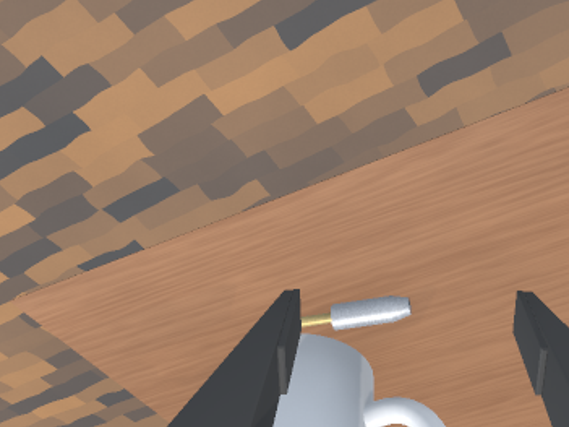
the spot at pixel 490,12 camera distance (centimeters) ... 13.9
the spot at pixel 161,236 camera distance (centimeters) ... 21.4
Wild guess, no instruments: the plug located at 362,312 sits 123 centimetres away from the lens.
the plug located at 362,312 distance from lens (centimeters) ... 21.8
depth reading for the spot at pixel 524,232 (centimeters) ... 19.1
